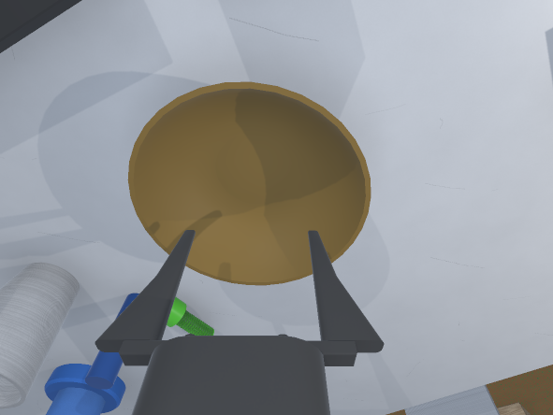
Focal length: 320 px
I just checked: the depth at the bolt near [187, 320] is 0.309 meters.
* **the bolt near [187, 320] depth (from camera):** 0.309 meters
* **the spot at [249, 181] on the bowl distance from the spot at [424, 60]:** 0.131 meters
